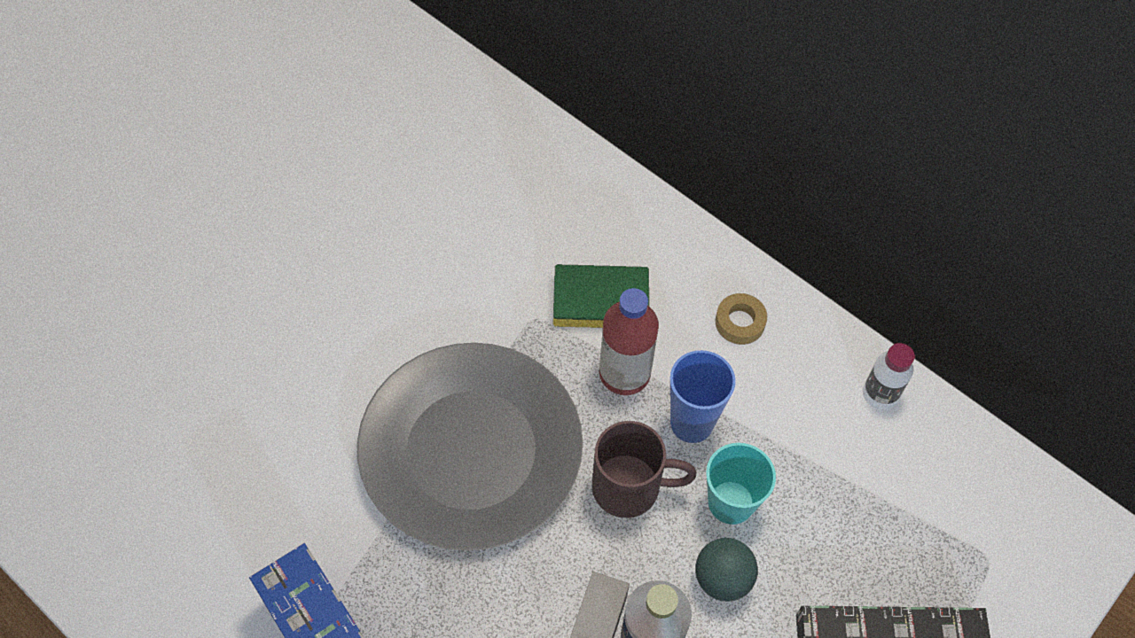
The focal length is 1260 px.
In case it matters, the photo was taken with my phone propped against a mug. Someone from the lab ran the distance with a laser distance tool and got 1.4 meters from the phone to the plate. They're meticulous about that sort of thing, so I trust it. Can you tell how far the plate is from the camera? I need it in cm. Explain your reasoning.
Depth: about 140.0 cm (your figure)
There's nothing to calculate: the depth is 140.0 cm.
